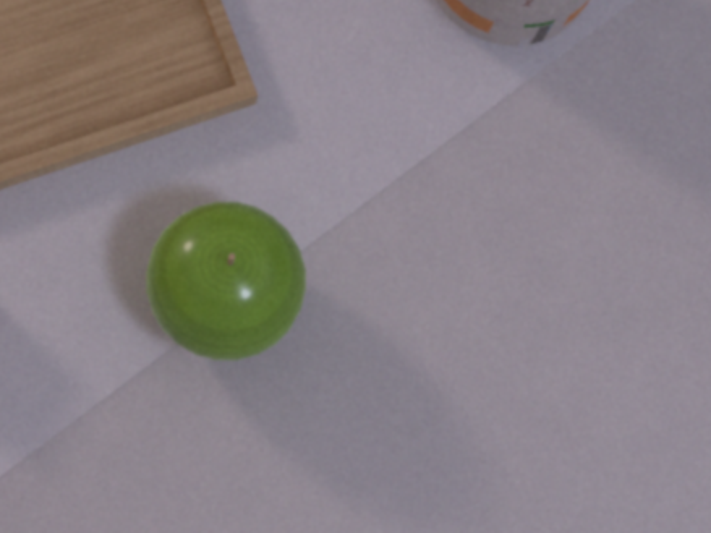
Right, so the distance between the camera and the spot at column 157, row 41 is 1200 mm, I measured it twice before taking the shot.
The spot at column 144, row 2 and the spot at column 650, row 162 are 315 mm apart.
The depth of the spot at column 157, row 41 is 1200 mm.
